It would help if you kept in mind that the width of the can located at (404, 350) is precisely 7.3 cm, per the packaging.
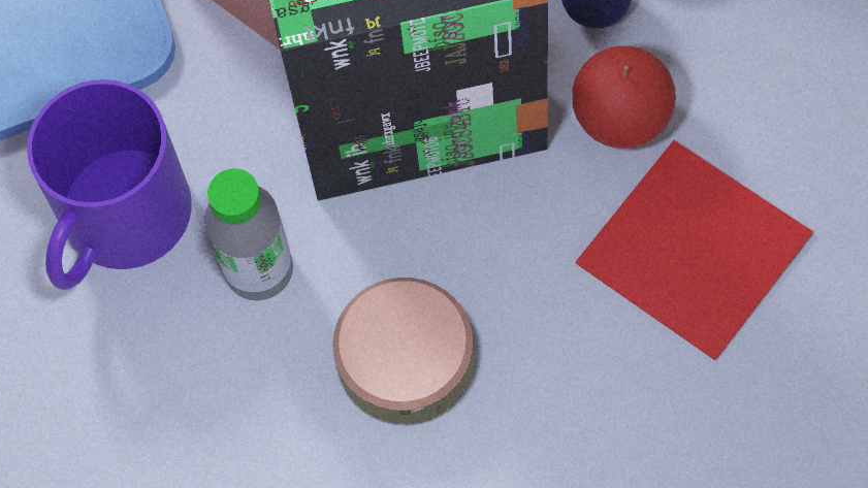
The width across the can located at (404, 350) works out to 7.3 cm.
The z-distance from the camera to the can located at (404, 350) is 108.4 cm.
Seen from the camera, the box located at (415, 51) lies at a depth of 102.3 cm.
